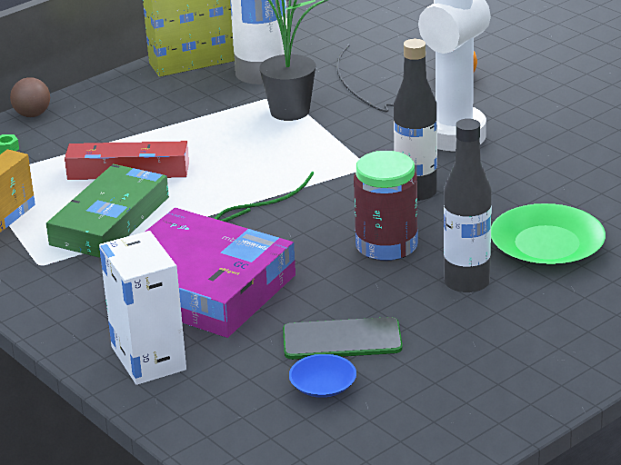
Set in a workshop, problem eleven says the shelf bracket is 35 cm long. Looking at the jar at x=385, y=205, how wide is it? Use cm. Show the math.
Depth ≈ 226.6 cm
Opposite edges: (355, 206), (416, 206)
Size in the image = 416 − 355 = 61 px
Focal length ≈ 1720 px
Actual size = depth × size in the image ÷ focal length = 226.6 × 61 ÷ 1720 = 8.0 cm
